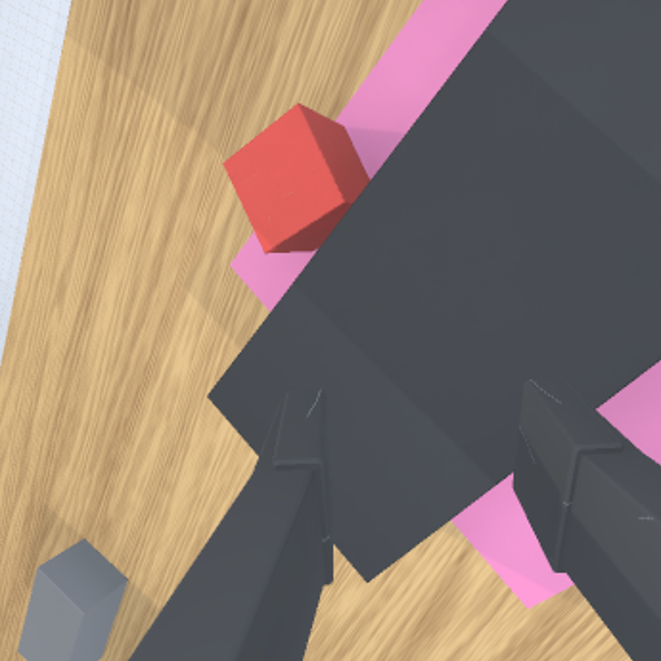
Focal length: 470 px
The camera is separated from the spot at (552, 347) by 0.14 meters.
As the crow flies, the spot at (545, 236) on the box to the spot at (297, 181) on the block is 0.1 meters.
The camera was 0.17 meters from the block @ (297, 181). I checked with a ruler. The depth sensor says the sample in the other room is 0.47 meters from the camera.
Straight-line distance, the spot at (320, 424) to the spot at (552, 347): 0.09 meters.
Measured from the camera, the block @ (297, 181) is 0.17 meters away.
